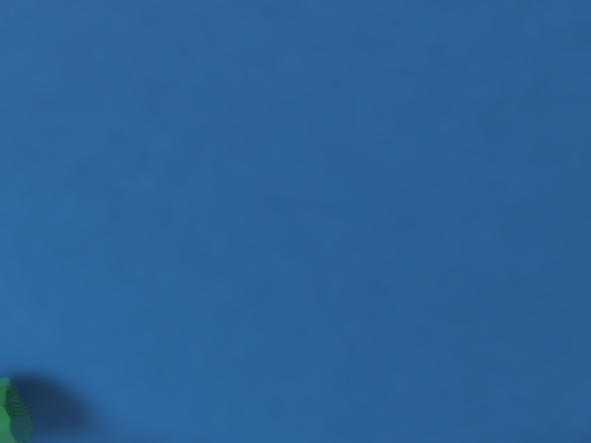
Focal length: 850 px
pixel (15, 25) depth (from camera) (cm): 10
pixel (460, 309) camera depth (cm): 14
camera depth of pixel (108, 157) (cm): 12
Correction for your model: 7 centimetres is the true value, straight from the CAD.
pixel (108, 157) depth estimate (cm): 7
